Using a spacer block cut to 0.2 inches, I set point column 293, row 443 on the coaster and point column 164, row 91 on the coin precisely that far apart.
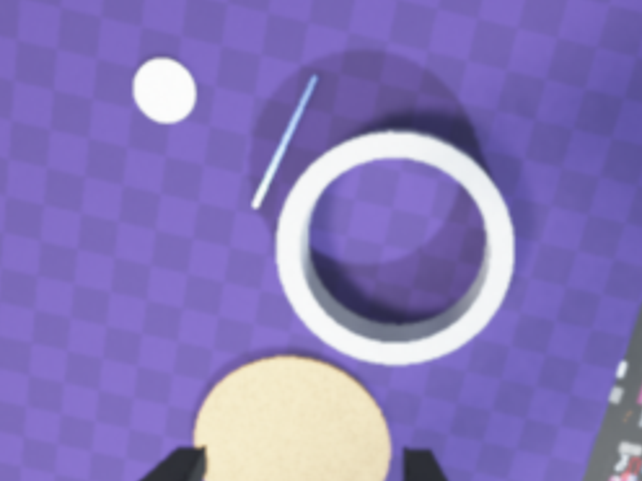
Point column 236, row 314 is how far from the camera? 13 inches
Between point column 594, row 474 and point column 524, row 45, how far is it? 39.2 inches
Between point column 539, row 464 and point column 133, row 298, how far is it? 7.8 inches
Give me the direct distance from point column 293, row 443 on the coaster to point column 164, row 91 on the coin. I think there's been a mix-up: it looks like 6.4 inches, not 0.2 inches.
